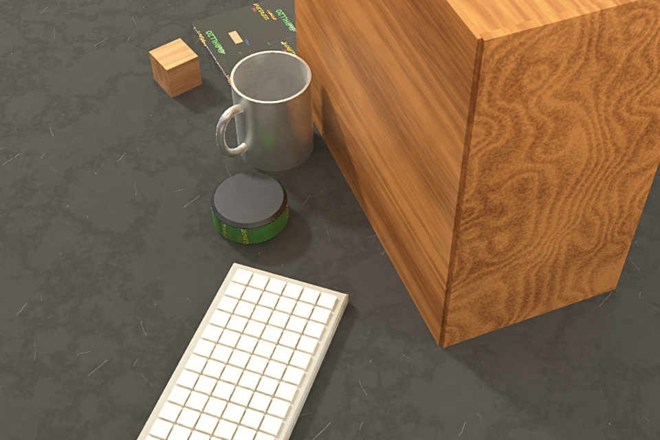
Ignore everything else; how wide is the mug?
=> ~0.101m
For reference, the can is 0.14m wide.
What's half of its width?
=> 0.07m
